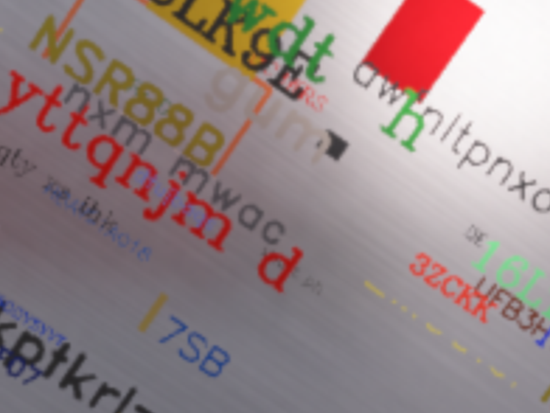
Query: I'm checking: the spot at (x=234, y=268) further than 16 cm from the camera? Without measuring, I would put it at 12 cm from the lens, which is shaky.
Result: Yes
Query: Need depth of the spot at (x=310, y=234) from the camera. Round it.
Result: ~24 cm
